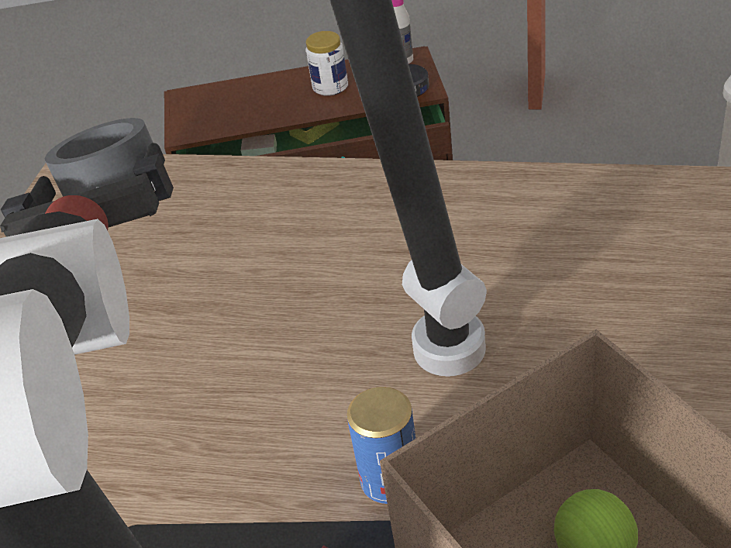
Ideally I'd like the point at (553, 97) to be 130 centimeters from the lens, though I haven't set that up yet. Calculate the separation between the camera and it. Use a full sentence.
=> The point at (553, 97) has a depth from the camera of 275.3 centimeters.
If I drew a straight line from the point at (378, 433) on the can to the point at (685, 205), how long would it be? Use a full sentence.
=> A straight line from the point at (378, 433) on the can to the point at (685, 205) would be 63.2 centimeters long.
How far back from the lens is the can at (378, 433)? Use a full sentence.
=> The can at (378, 433) sits 98.2 centimeters from the camera.
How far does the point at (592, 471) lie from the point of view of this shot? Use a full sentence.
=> The depth of the point at (592, 471) is 105.7 centimeters.
